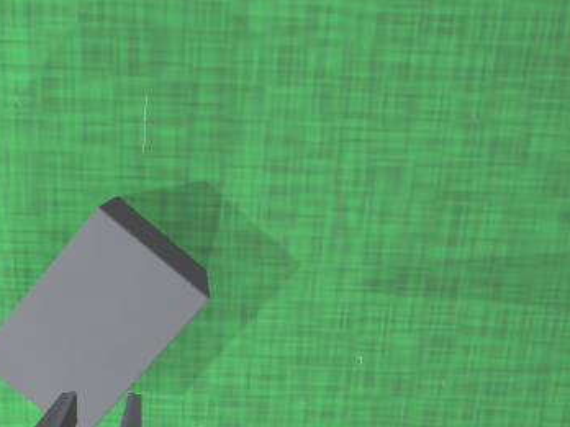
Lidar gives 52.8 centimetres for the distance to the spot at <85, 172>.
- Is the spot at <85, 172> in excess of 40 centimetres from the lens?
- Yes.
